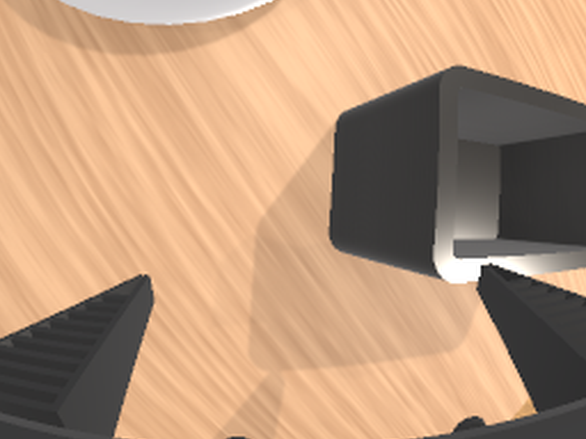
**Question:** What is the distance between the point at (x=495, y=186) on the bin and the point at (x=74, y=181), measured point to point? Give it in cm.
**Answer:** about 21.9 centimetres

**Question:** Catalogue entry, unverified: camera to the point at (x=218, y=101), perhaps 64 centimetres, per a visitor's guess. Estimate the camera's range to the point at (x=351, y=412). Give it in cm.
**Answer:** about 21 centimetres

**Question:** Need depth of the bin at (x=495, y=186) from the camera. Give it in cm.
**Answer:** about 22.8 centimetres

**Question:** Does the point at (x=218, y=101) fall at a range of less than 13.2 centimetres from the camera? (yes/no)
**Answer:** no

